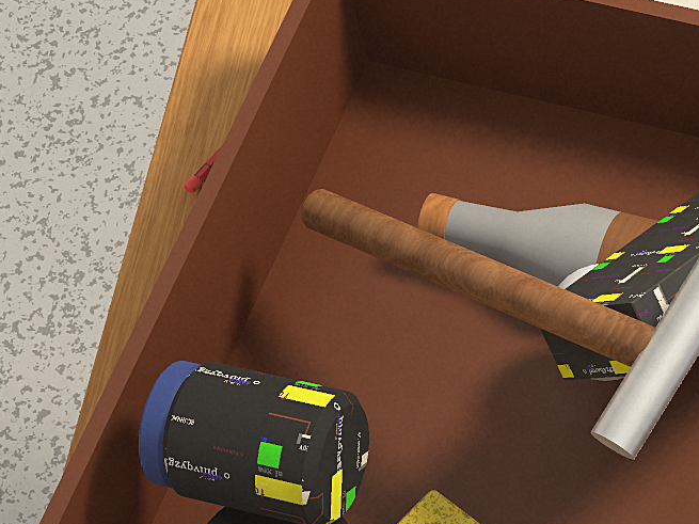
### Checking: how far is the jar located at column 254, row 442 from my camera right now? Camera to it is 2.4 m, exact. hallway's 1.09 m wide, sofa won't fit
2.4 m

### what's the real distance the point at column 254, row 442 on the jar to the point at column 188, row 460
0.05 m

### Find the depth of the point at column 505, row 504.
2.55 m

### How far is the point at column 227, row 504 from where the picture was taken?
2.43 m

